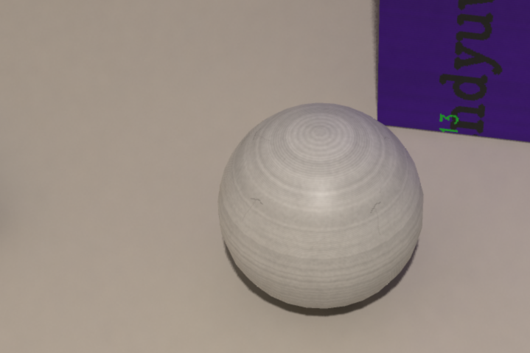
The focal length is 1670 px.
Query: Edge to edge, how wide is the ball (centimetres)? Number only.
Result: 4.2
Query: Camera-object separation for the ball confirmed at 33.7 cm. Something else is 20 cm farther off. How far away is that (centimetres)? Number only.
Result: 53.7
